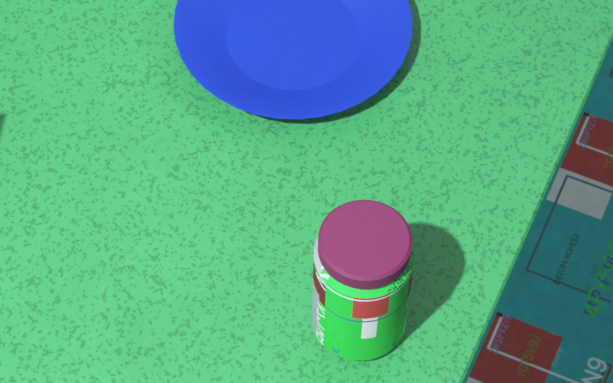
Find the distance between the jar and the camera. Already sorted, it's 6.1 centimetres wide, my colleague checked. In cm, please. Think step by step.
Physical size ≈ 6.1 cm (as stated)
Edges: (312, 278), (411, 281)
Apparent size = √((411 - 312)² + (281 - 278)²) = 99 px
Focal length ≈ 1610 px
Distance from the camera = focal length × physical size / apparent size = 1610 × 6.1 / 99 = 99.2 cm
